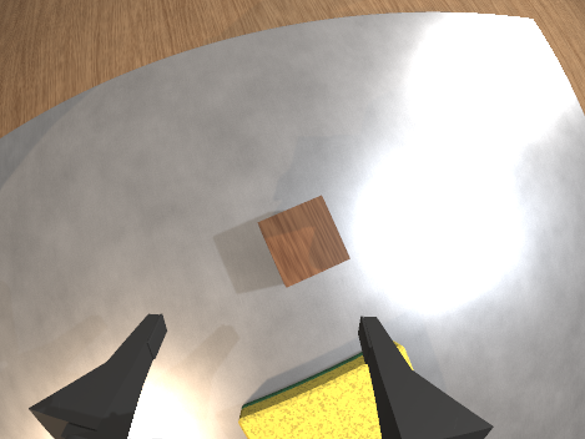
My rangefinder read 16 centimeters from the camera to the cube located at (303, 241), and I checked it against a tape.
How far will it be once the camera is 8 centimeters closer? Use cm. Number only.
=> 8
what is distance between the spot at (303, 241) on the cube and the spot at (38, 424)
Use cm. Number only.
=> 25.6
